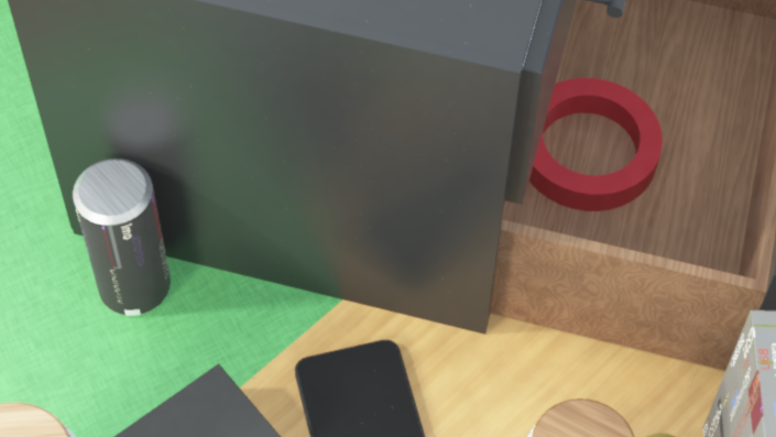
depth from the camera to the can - 43 inches
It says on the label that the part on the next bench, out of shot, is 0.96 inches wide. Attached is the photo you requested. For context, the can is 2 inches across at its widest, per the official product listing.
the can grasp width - 2 inches
